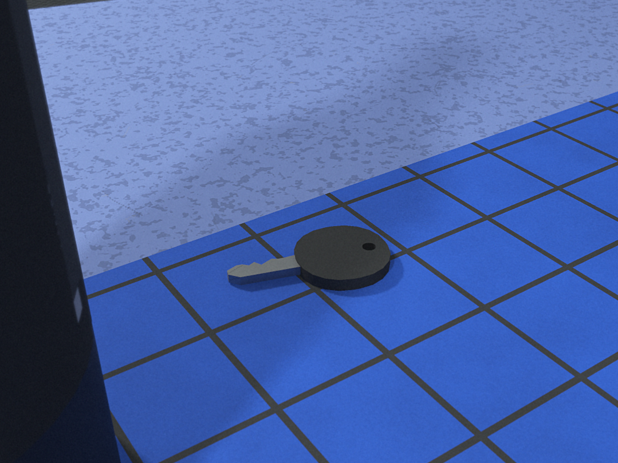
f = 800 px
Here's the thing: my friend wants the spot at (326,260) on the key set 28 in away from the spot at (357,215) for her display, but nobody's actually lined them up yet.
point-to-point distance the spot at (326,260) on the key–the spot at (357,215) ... 1.3 in
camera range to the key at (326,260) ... 9 in
